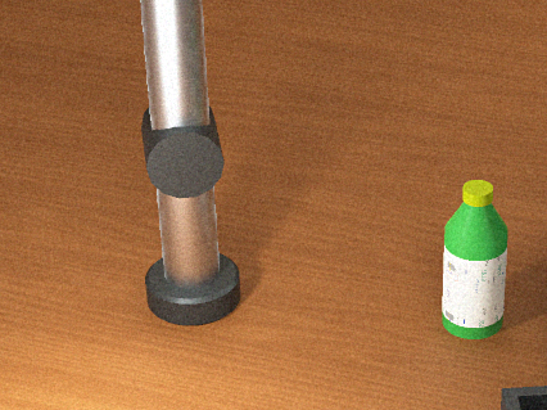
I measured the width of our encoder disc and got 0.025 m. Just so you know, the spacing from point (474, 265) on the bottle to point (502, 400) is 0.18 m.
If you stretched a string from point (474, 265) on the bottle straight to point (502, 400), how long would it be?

0.18 m

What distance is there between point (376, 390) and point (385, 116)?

0.55 m

